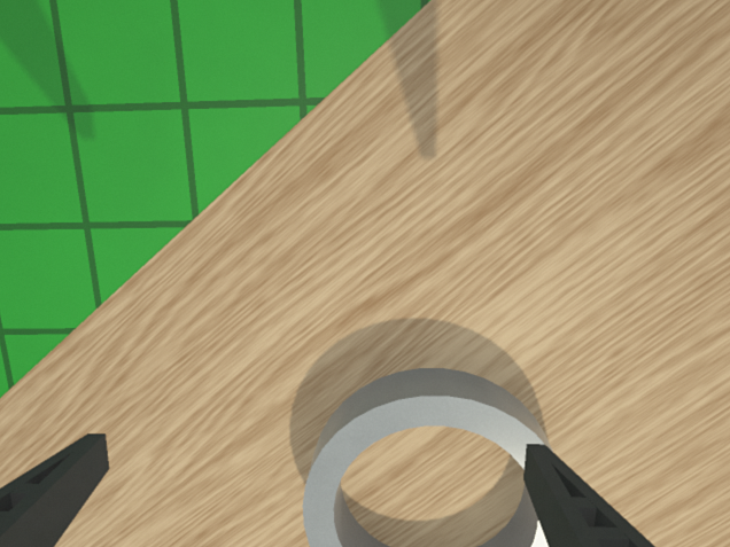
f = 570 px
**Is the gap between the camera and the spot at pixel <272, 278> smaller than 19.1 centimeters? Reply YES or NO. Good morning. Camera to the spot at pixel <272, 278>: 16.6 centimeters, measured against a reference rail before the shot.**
YES

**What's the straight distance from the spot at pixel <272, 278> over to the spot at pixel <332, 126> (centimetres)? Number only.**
4.7

